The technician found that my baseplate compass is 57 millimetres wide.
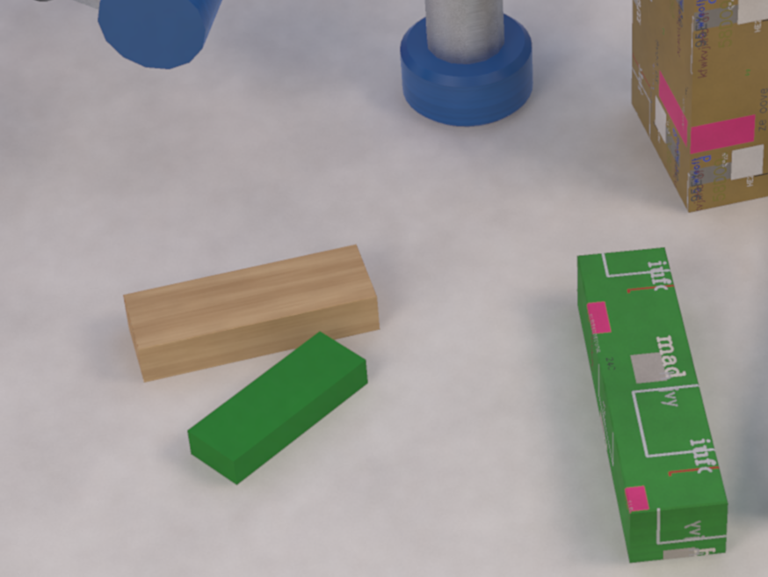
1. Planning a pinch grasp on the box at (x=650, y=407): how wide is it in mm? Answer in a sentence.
The box at (x=650, y=407) has a width of 49 millimetres.
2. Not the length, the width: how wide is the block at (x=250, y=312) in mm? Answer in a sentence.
Edge to edge, the block at (x=250, y=312) spans 47 millimetres.
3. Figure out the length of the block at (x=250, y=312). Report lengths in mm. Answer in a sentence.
The longest visible dimension of the block at (x=250, y=312) is 122 millimetres.
